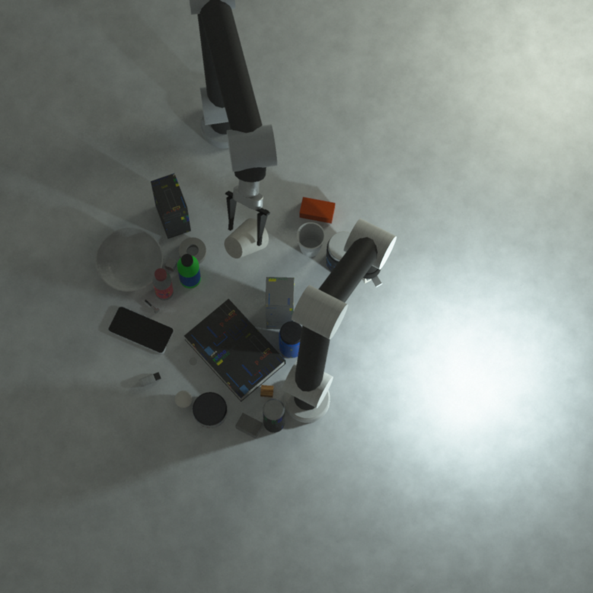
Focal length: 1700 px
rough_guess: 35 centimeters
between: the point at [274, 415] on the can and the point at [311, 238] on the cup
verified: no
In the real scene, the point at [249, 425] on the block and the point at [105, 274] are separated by 54 centimeters, point to point.
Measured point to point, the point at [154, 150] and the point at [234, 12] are 45 centimeters apart.
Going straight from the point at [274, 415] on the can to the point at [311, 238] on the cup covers 52 centimeters.
